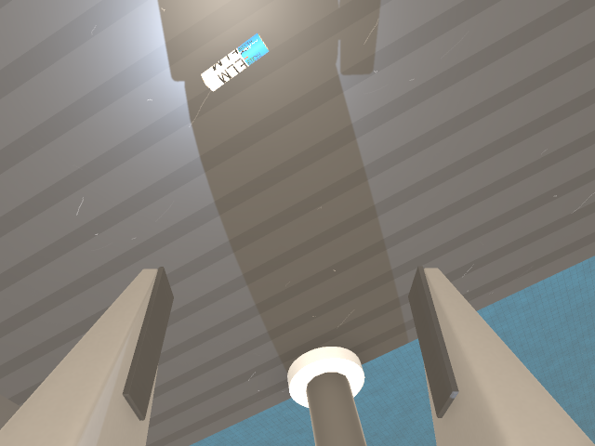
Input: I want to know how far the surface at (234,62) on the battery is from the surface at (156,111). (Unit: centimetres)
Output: 7.3
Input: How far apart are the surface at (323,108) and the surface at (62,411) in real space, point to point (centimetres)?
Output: 30.1
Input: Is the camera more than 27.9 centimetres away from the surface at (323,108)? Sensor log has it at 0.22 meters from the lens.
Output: Nope
